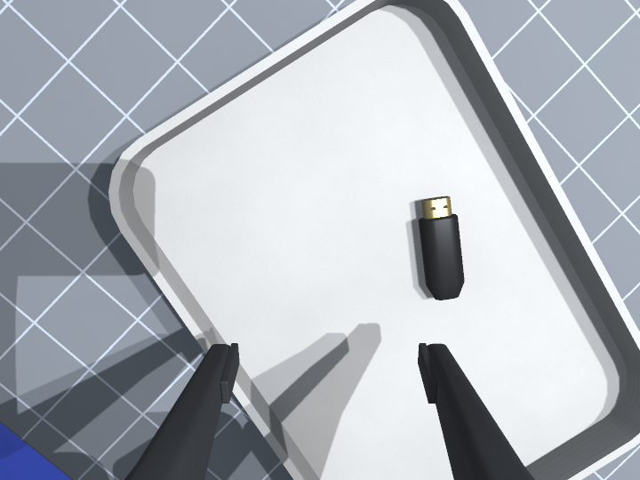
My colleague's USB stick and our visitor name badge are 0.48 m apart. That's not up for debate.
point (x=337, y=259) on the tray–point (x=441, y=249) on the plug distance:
0.04 m
